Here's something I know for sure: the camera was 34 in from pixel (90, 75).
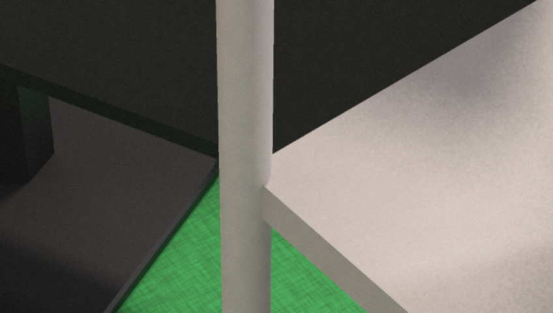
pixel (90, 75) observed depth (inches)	34
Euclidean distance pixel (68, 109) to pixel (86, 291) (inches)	5
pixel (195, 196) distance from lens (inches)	38
